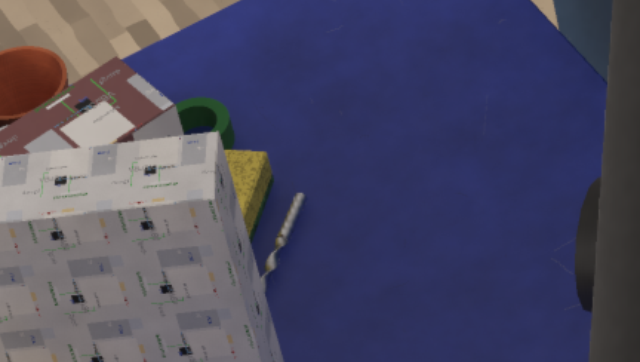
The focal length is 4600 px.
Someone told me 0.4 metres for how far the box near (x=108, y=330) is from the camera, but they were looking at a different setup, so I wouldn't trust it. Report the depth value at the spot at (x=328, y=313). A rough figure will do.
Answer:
2.9 metres
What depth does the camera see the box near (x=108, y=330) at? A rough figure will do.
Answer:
2.7 metres
